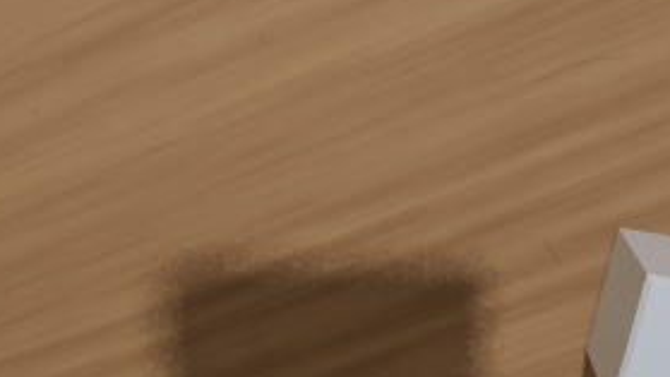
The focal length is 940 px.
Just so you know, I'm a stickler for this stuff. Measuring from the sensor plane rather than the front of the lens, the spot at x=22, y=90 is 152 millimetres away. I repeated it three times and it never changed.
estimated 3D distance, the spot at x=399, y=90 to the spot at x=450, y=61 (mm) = 9
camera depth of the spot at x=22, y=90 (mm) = 152
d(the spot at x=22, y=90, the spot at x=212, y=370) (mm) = 55
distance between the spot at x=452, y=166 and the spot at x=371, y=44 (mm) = 23
